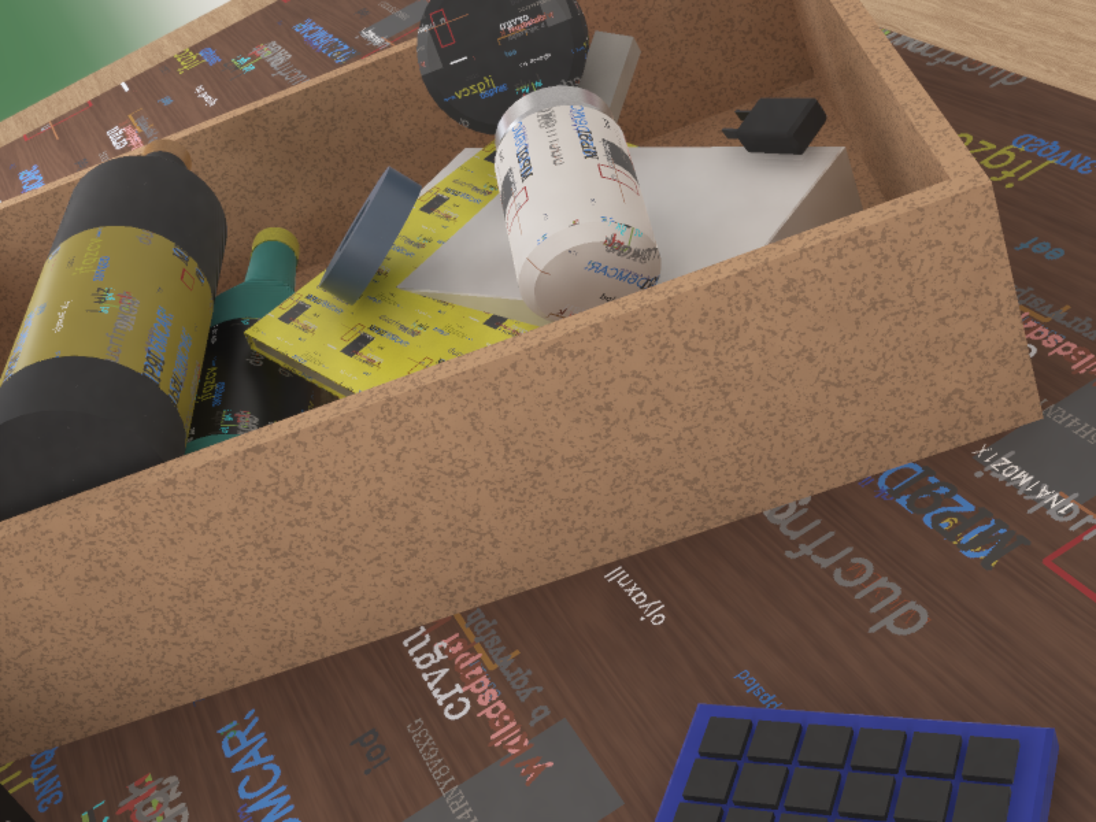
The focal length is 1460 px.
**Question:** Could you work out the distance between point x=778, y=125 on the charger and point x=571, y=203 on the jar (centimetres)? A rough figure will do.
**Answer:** 14

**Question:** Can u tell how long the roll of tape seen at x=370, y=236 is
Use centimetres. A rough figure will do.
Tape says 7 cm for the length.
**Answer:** 7

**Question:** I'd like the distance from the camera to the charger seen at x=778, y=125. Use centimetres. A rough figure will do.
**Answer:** 73

